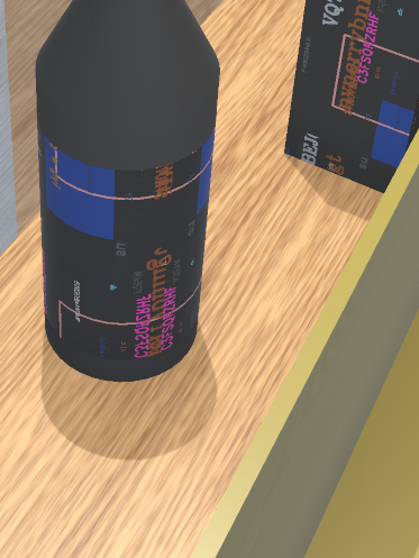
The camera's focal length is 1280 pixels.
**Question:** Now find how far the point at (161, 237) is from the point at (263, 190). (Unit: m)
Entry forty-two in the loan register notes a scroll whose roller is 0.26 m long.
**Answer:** Around 0.157 m

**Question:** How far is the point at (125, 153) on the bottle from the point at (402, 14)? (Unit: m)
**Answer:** Around 0.177 m

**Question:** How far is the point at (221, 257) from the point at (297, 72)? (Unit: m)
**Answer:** Around 0.098 m

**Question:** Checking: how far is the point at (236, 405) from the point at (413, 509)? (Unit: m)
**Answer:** Around 0.085 m

